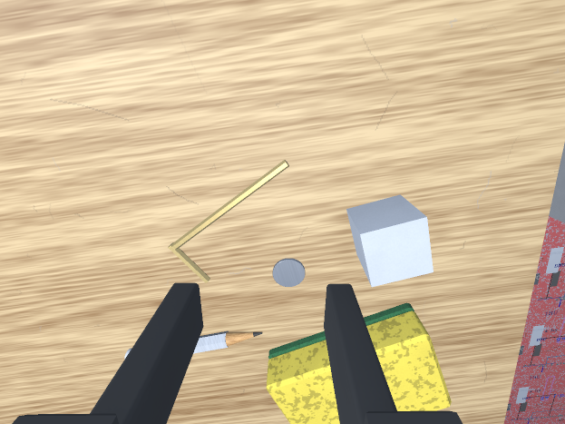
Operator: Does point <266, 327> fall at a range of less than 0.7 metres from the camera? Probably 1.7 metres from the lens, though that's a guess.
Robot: yes
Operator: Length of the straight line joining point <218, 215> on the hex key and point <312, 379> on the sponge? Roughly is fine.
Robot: 0.11 metres
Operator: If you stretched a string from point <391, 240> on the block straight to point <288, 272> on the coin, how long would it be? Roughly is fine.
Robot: 0.06 metres
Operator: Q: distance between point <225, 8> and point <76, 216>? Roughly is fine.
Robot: 0.13 metres
